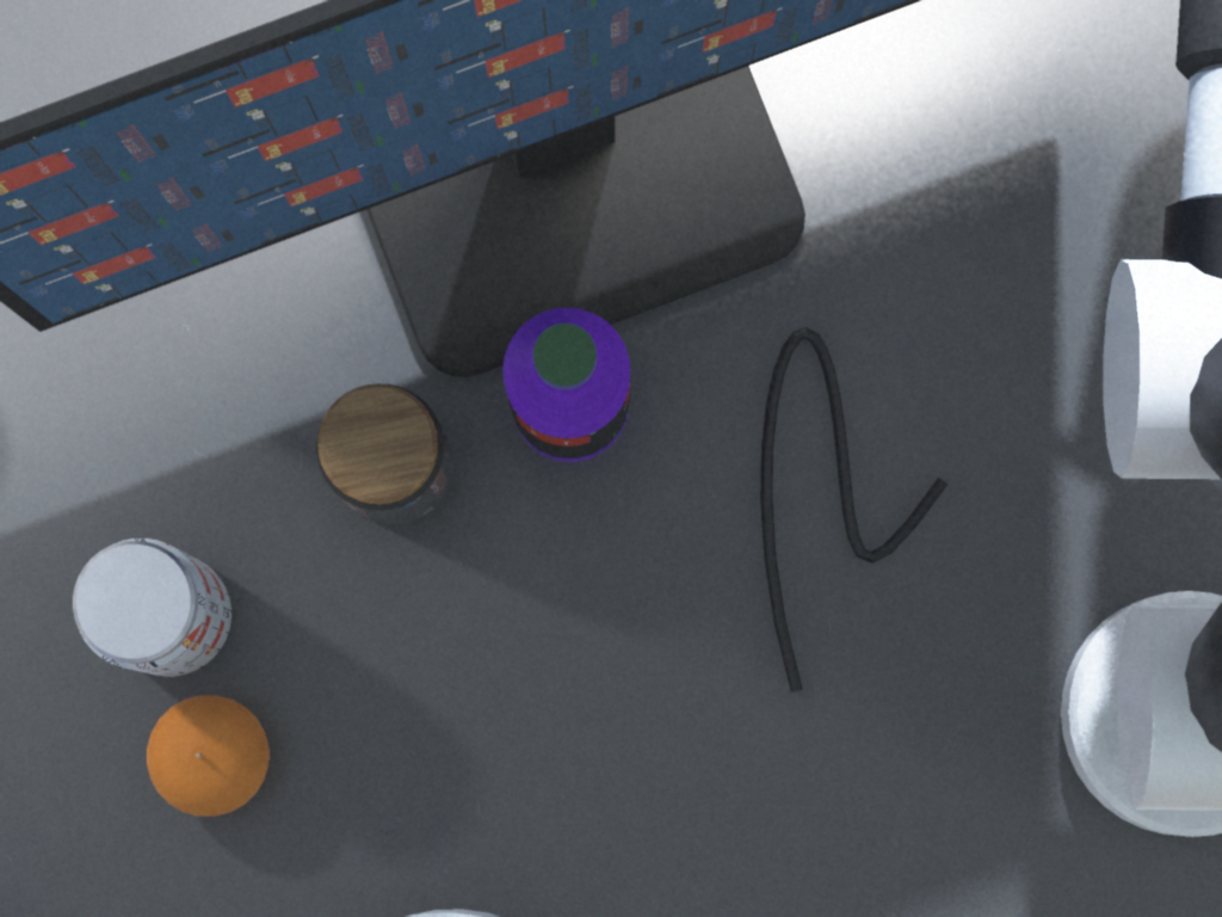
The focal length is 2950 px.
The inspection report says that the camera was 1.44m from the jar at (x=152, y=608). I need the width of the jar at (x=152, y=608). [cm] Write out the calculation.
Depth ≈ 144.0 cm (your figure)
Edge pixels: (123, 666), (180, 551)
Size in pixels = √((180 - 123)² + (666 - 551)²) = 128 px
Real size = depth · size in pixels / focal length = 144.0 · 128 / 2950 = 6.2 cm
